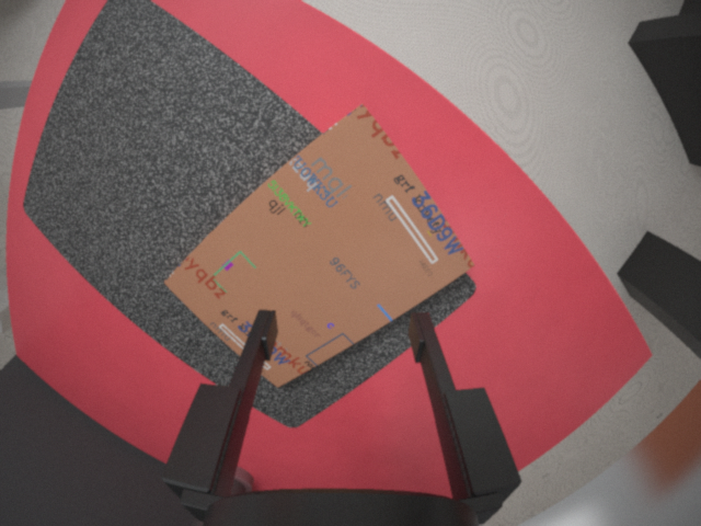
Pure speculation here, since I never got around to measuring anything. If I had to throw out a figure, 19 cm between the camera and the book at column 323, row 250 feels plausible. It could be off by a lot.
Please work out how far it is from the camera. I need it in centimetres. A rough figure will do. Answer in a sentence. The range from the camera to the book at column 323, row 250 is 24 cm.
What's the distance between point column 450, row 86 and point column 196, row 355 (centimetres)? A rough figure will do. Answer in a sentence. In the real scene, point column 450, row 86 and point column 196, row 355 are separated by 110 cm, point to point.
